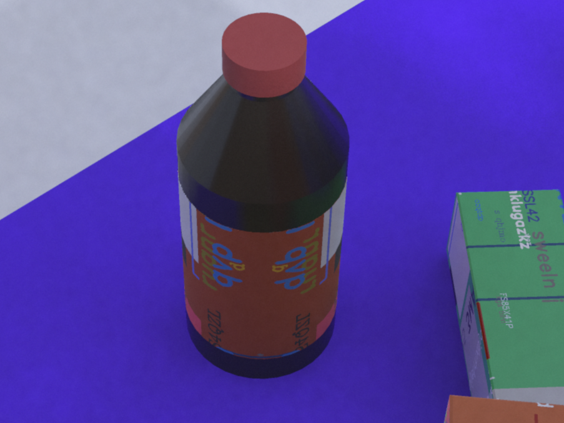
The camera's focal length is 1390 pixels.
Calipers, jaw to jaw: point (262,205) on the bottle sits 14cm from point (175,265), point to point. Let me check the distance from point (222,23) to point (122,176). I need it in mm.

1196 millimetres.

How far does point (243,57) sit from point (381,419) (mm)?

187 millimetres.

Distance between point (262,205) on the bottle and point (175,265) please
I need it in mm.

140 millimetres.

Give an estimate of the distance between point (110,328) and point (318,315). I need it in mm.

100 millimetres.

